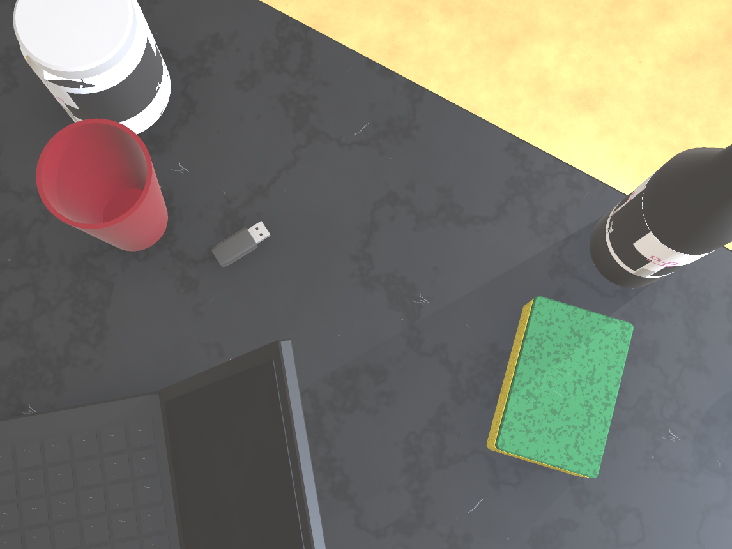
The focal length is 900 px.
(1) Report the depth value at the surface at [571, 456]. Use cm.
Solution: 59.2
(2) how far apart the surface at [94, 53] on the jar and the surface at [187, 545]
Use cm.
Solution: 31.7
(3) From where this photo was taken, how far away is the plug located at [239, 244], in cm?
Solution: 64.3
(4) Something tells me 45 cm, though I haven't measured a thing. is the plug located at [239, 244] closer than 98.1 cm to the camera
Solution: yep
